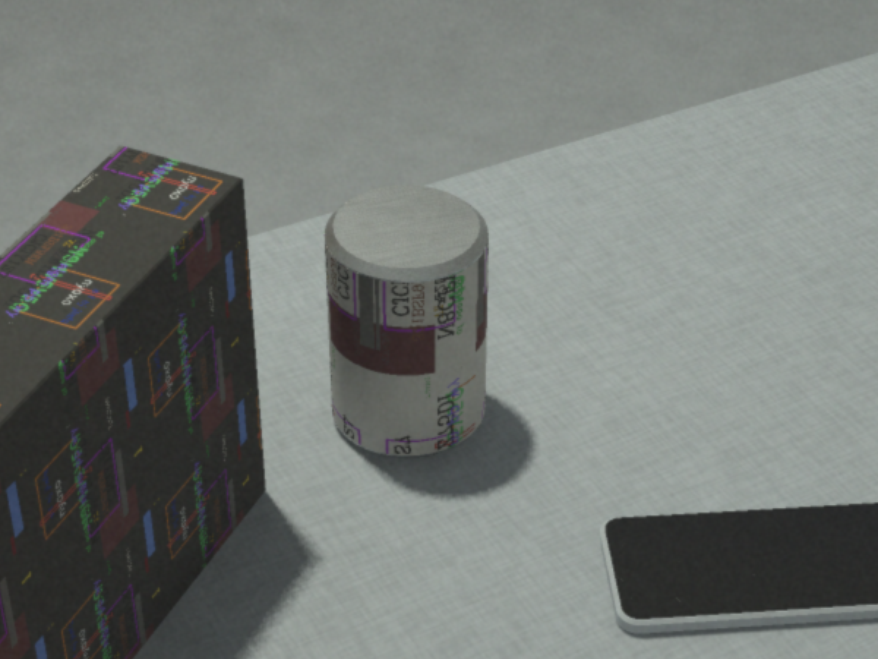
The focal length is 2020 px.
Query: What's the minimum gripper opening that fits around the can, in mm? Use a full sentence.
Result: Edge to edge, the can spans 72 millimetres.
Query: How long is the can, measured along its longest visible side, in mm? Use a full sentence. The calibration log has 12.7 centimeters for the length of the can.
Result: The span of the can along its longest direction is 127 millimetres.
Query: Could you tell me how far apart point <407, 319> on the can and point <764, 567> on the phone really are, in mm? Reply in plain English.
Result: Straight-line distance, point <407, 319> on the can to point <764, 567> on the phone: 194 millimetres.
